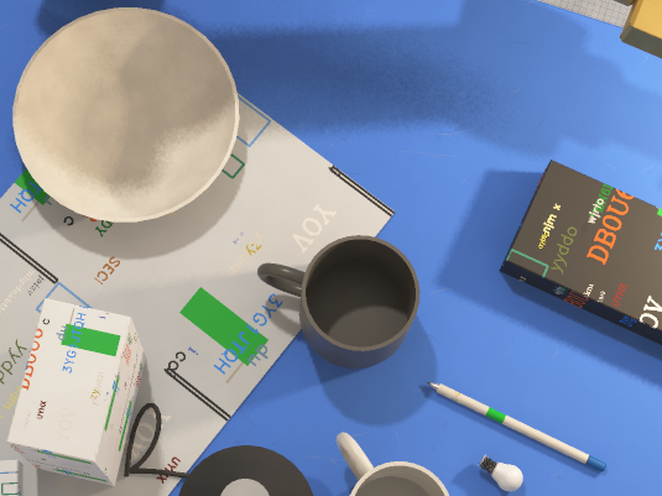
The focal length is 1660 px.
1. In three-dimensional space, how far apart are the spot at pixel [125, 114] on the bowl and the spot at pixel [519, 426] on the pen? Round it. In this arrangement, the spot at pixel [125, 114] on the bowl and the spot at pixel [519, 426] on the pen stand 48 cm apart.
The straight-line distance between the spot at pixel [125, 114] on the bowl and the spot at pixel [519, 426] on the pen is 48 cm.
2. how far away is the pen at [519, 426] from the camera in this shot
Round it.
In camera coordinates, the pen at [519, 426] has a depth of 155 cm.
